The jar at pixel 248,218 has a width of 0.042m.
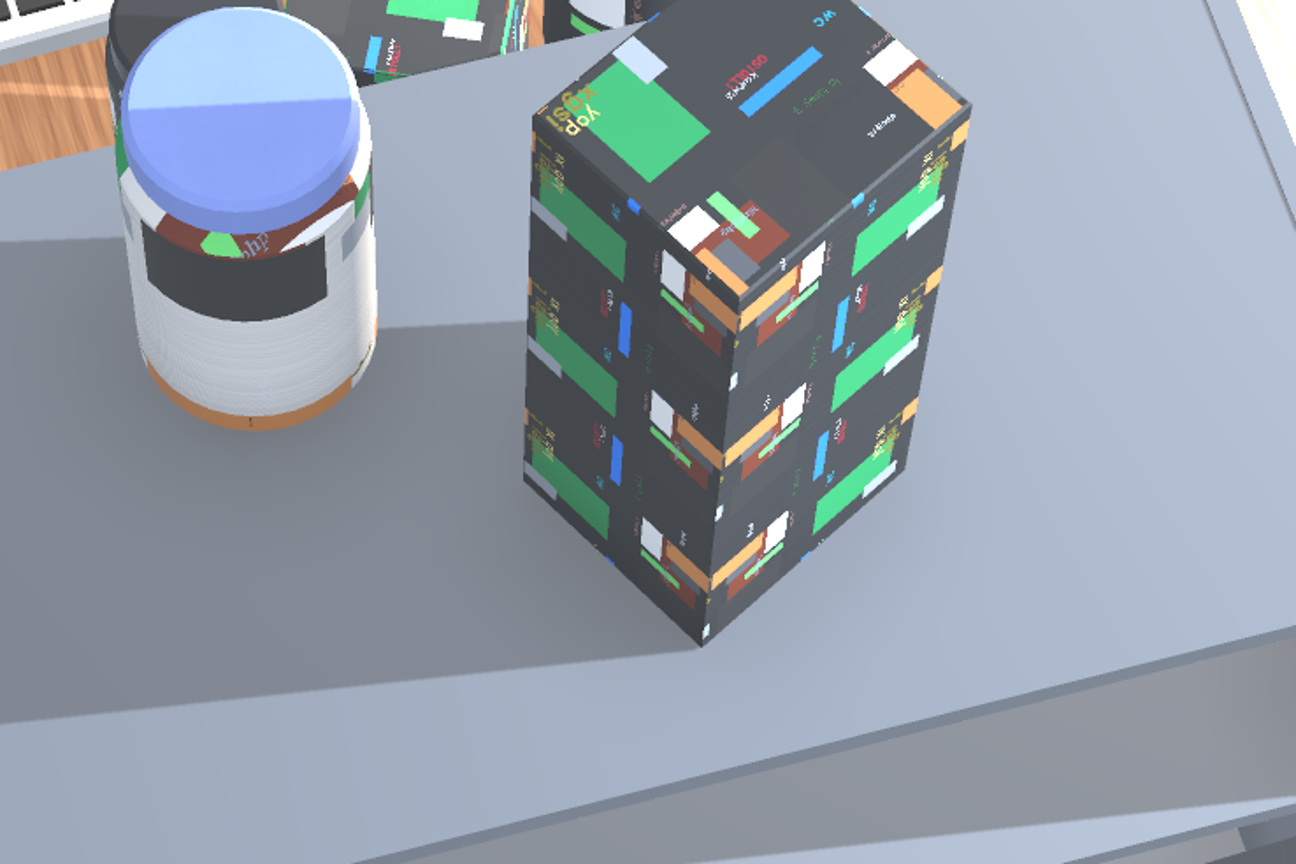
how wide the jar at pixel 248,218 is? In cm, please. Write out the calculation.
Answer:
Physical span = 4.2 cm (from the question)
There's nothing to calculate: the width is 4.2 cm.
